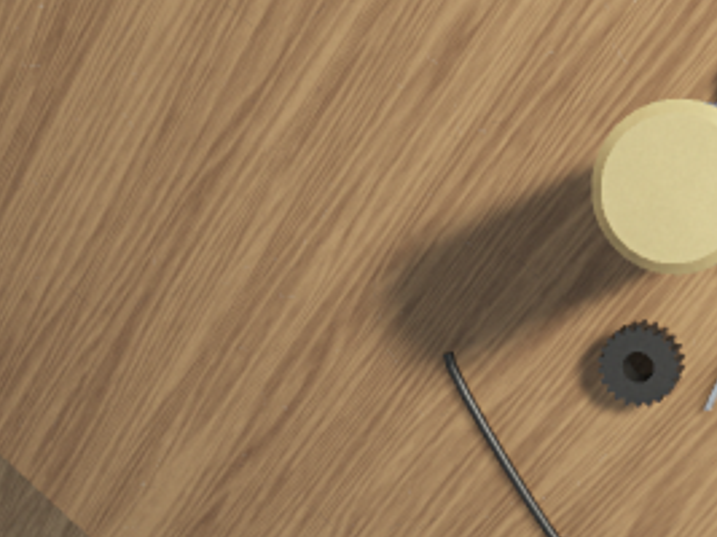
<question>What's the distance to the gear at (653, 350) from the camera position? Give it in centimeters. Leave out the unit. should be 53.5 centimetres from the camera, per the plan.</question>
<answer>40.8</answer>
